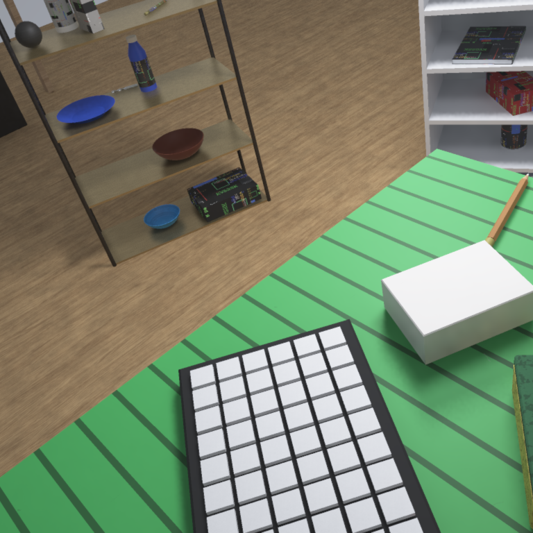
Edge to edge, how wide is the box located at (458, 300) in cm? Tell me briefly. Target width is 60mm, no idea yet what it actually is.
In reality, the box located at (458, 300) is 9.4 centimeters wide.
